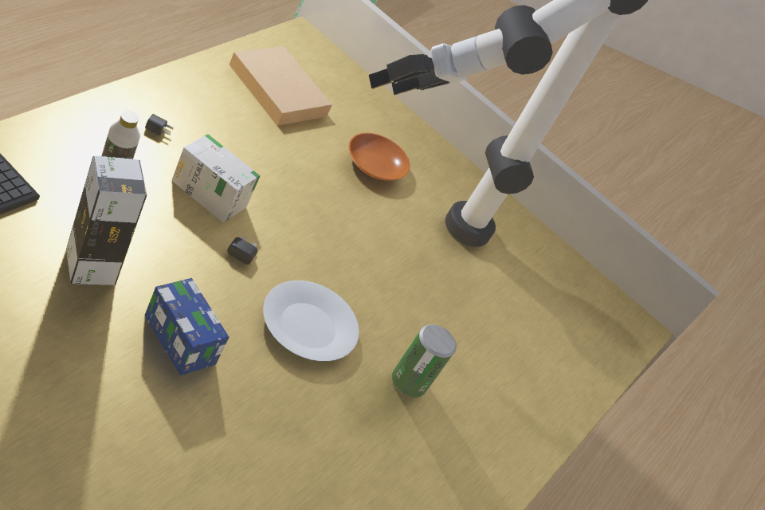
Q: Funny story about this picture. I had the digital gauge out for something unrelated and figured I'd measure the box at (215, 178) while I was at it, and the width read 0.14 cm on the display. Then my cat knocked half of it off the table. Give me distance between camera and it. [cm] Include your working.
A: 0.14 cm can't be right, so I'll go by the picture.
Actual size ≈ 14.4 cm
Endpoints: (182, 151), (247, 203)
Size in the image = sqrt((247 - 182)^2 + (203 - 151)^2) = 83 px
Focal length ≈ 1050 px
Depth = focal length * actual size / size in the image = 1050 * 14.4 / 83 = 182.2 cm
